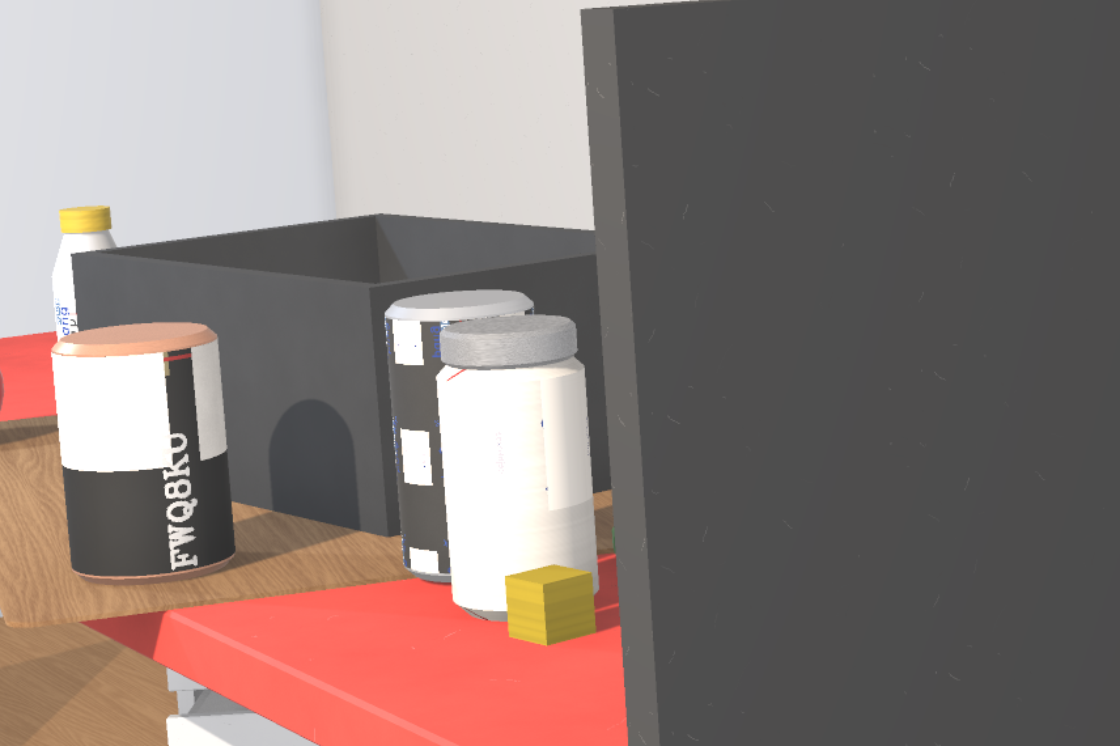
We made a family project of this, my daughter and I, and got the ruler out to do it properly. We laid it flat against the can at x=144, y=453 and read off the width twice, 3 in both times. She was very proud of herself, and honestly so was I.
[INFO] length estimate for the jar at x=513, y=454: 4 in
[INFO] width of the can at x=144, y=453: 3 in
